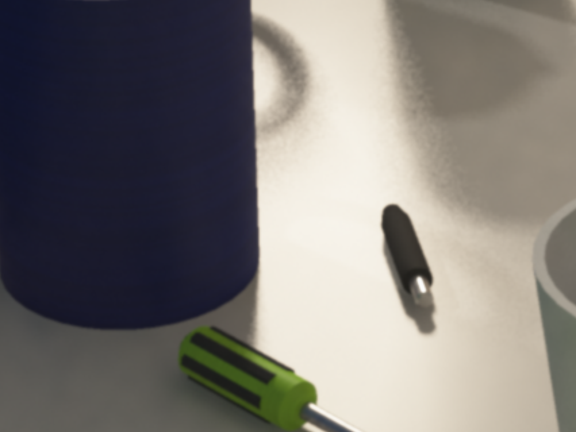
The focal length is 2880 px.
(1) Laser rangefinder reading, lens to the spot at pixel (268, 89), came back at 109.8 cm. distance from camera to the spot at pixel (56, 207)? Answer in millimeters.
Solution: 935 mm
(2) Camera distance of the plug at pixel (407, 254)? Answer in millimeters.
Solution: 971 mm
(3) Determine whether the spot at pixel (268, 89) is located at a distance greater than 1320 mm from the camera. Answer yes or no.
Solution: no
